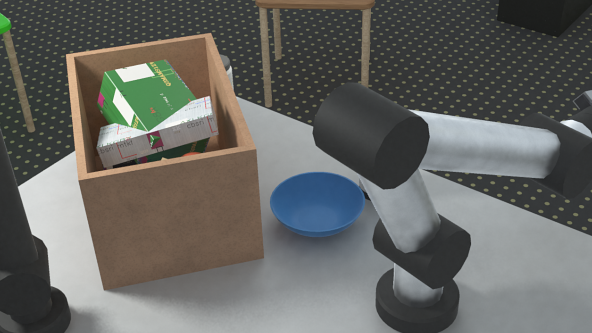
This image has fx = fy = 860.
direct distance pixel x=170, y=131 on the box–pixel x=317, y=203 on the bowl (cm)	31
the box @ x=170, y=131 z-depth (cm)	134
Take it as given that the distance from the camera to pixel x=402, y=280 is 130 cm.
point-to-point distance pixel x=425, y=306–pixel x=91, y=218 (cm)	53
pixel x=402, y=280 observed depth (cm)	130
